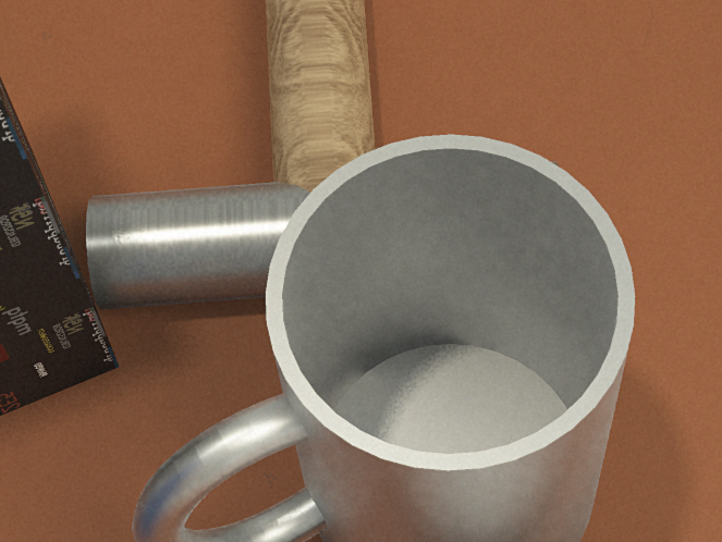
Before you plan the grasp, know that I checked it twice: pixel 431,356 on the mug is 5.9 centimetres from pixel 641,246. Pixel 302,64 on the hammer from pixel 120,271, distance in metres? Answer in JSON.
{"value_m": 0.067}
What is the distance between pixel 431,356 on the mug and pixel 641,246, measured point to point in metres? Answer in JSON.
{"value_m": 0.059}
